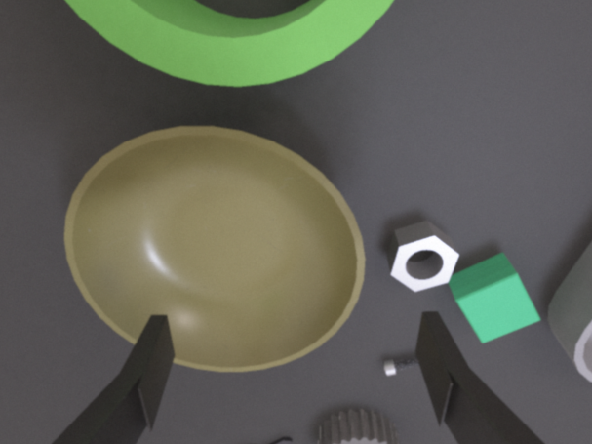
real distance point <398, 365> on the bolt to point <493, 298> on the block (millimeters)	67
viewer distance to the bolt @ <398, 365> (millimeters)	230
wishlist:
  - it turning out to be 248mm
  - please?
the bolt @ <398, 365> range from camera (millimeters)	230
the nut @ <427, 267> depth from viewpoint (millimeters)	196
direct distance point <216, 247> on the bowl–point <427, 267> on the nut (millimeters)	96
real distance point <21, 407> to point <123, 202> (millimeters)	177
